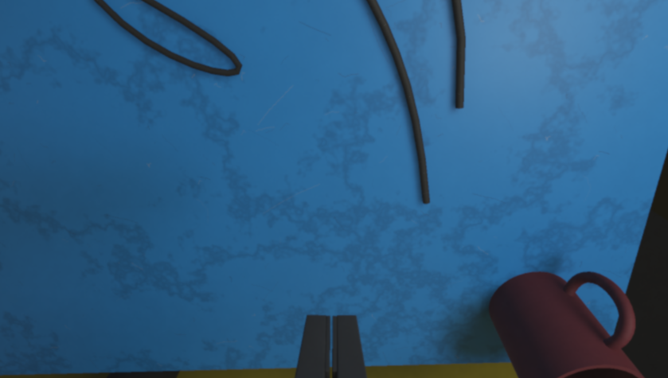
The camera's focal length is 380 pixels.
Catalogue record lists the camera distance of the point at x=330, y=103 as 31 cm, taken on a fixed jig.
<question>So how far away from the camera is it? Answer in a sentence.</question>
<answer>The camera is 31 cm from the point at x=330, y=103.</answer>
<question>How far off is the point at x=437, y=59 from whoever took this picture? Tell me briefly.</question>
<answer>29.2 cm.</answer>
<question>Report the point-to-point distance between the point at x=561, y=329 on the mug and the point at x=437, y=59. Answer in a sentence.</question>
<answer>It comes to 23.7 cm.</answer>
